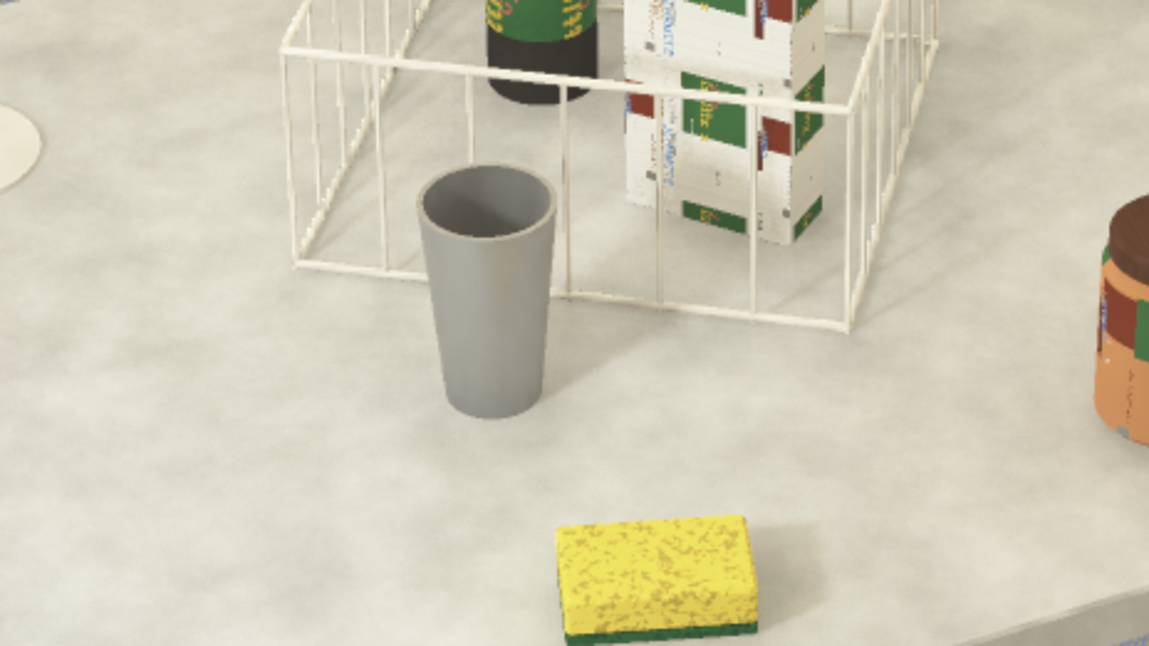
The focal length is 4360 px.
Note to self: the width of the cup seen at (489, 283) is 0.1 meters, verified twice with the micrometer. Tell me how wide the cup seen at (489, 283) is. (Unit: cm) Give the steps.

True size ~ 10.0 cm (from the question)
There's nothing to calculate: the width is 10.0 cm.
